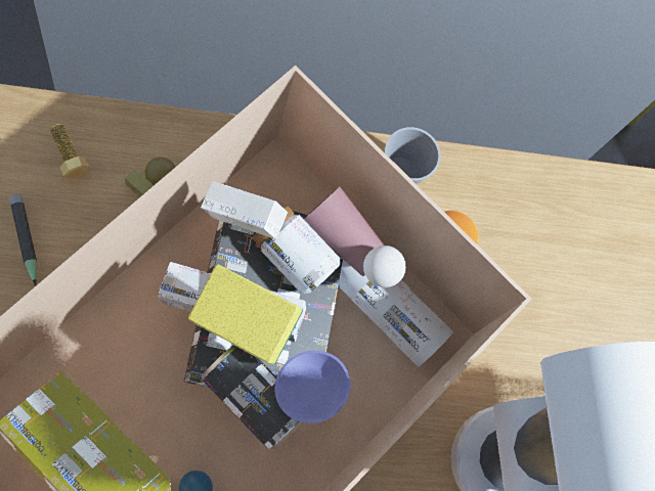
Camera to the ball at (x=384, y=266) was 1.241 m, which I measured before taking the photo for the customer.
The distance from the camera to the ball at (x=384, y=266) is 1.241 m.
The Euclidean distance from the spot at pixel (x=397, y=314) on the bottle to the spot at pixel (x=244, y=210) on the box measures 0.267 m.
